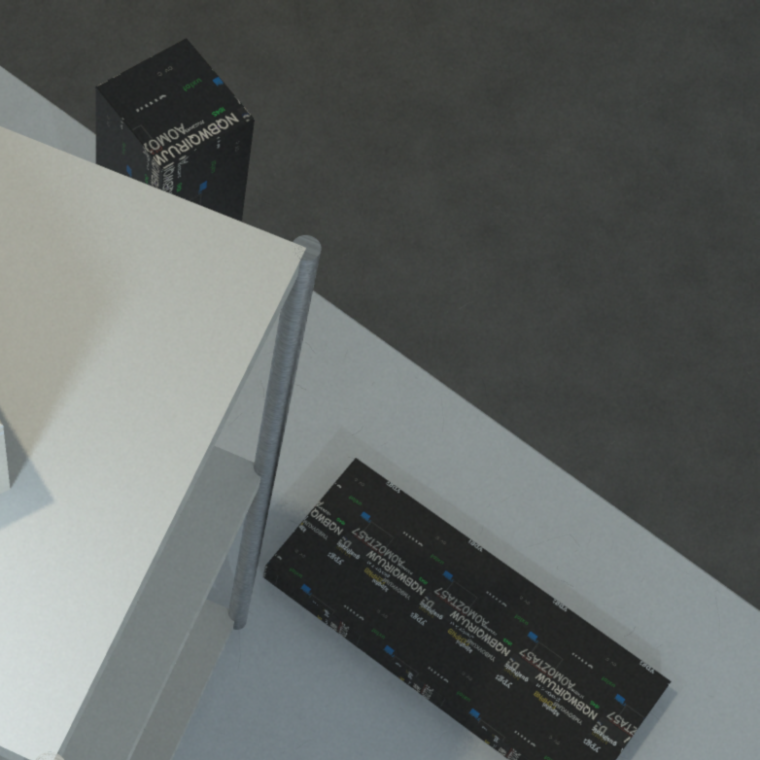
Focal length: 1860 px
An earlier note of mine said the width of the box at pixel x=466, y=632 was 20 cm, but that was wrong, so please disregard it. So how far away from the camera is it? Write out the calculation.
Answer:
Real size ≈ 10.3 cm
Opposite edges: (419, 693), (509, 566)
Size in pixels = sqrt((509 - 419)^2 + (693 - 566)^2) = 156 px
Distance from the camera = focal length * real size / size in pixels = 1860 * 10.3 / 156 = 122.8 cm
